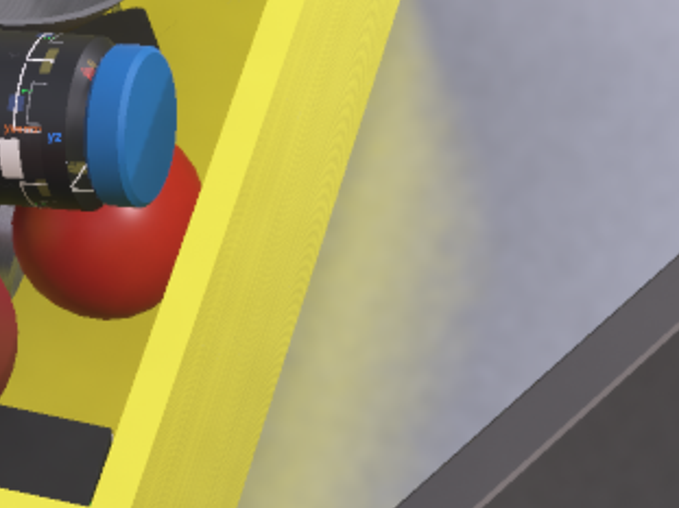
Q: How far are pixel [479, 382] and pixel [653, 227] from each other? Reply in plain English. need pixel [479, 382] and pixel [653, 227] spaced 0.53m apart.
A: Roughly 0.1m in a straight line.
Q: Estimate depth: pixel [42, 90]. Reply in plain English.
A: I'd say 1.28m.
